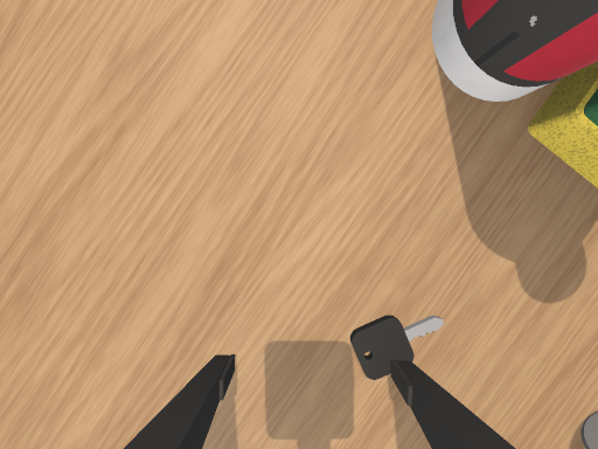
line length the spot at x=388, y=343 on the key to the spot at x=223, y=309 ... 7.7 cm
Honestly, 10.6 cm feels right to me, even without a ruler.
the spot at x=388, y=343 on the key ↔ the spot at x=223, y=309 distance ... 7.7 cm
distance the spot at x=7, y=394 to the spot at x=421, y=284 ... 19.4 cm
